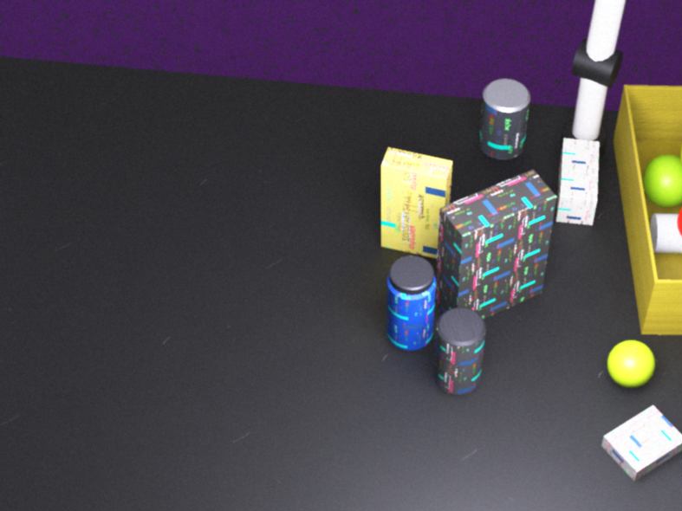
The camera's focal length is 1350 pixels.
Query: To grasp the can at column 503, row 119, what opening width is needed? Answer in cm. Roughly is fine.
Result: About 7 cm.
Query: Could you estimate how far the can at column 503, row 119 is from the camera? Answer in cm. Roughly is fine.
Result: About 209 cm.
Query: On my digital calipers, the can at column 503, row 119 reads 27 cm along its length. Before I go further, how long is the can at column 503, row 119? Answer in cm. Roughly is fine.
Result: 27 cm.
